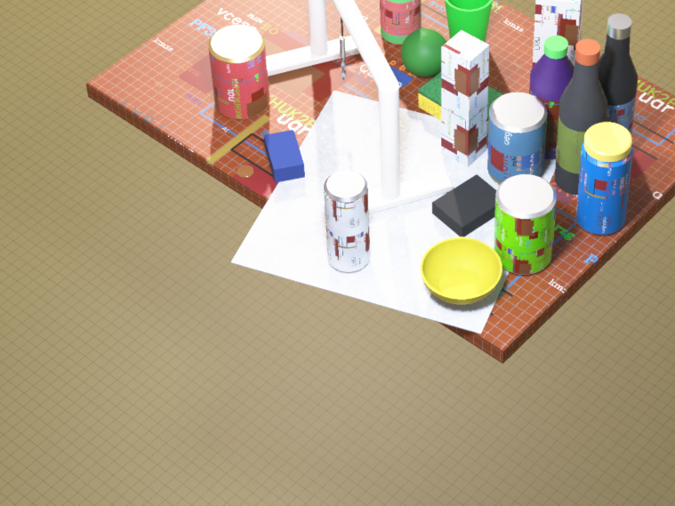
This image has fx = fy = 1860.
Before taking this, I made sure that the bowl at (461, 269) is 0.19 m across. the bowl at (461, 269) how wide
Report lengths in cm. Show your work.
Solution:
Actual span = 19.0 cm, as given
No estimate is needed, so the answer is 19.0 cm.
